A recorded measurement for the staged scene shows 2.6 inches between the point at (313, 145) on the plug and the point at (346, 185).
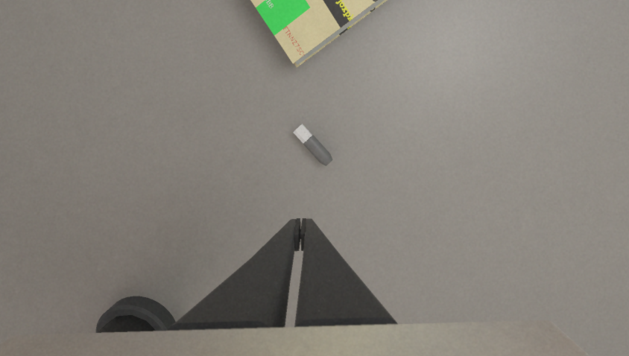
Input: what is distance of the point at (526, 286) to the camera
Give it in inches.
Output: 15.3 inches
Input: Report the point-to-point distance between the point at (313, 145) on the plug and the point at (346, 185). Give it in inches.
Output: 2.6 inches
